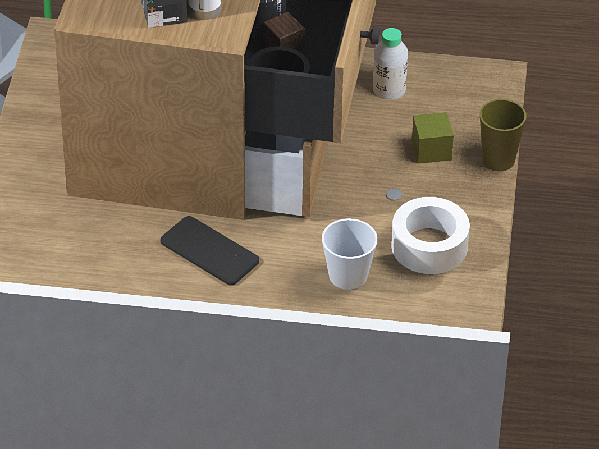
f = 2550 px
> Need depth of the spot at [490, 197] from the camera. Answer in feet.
The depth is 12.8 ft.
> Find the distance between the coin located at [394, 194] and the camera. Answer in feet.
12.8 ft, roughly.
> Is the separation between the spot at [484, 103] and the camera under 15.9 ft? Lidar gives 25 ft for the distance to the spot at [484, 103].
no
